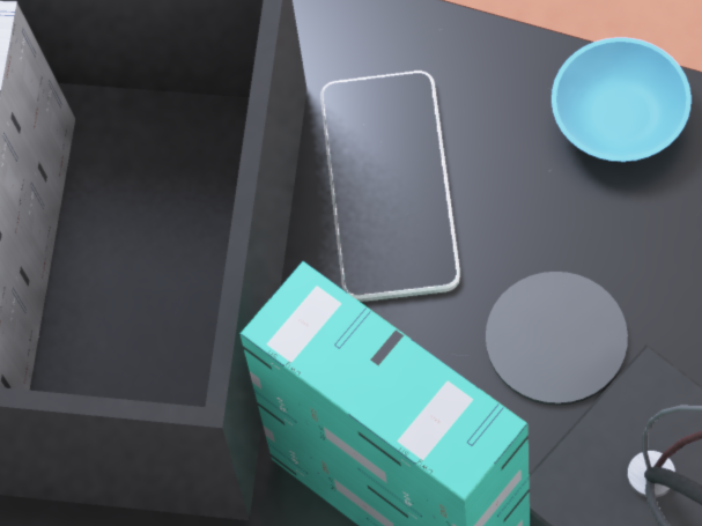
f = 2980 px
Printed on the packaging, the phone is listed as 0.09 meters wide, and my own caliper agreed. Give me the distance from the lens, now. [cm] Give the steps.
Real size = 9.0 cm, as given
Edges: (331, 193), (446, 179)
Size in pixels = sqrt((446 - 331)^2 + (193 - 179)^2) = 116 px
Depth = focal length * real size / size in pixels = 2980 * 9.0 / 116 = 231.2 cm
